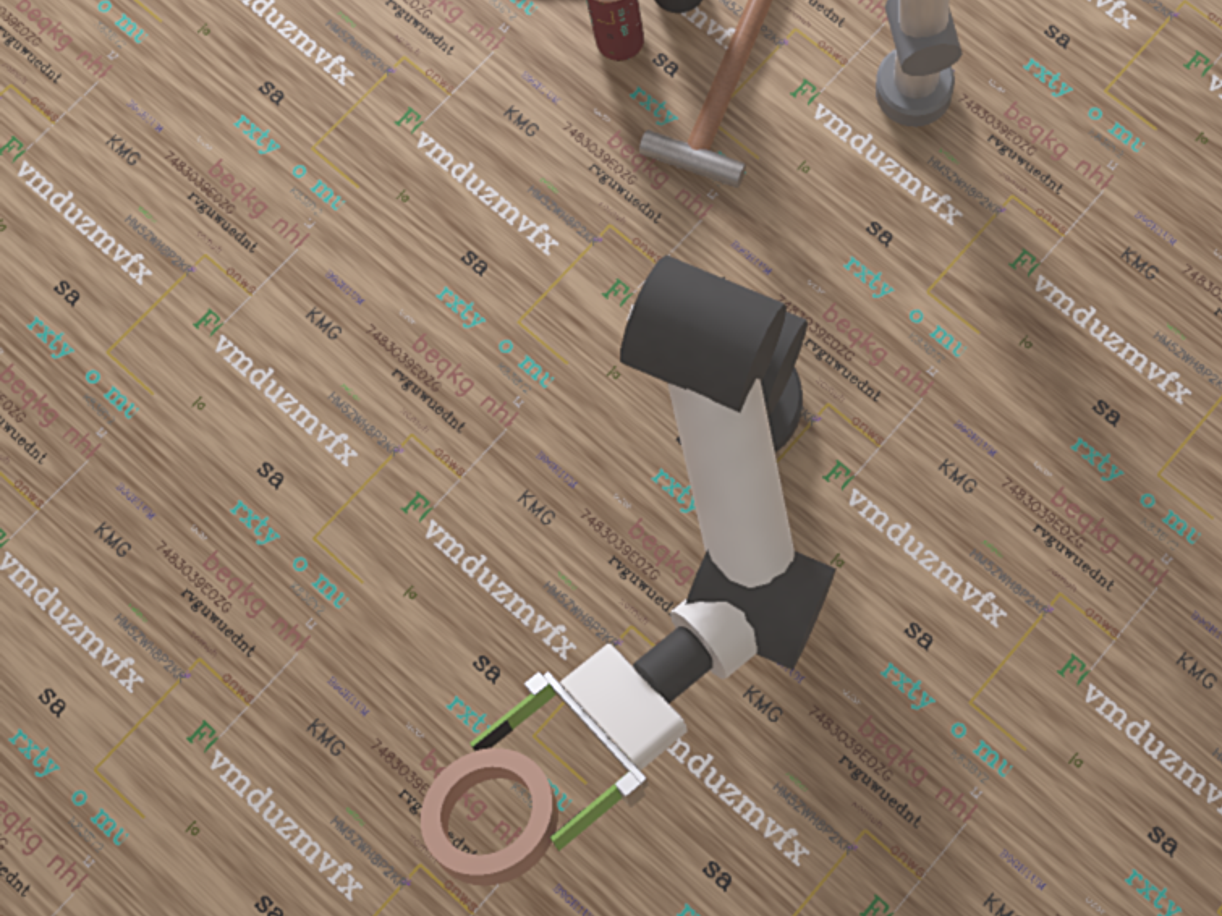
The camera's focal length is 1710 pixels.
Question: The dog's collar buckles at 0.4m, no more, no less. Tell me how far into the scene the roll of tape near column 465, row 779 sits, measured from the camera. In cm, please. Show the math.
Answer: Real span ≈ 10.7 cm
Opposite edges: (429, 847), (550, 786)
Apparent span = √((550 − 429)² + (847 − 786)²) = 136 px
Depth = focal length × real span ÷ apparent span = 1710 × 10.7 ÷ 136 = 134.5 cm
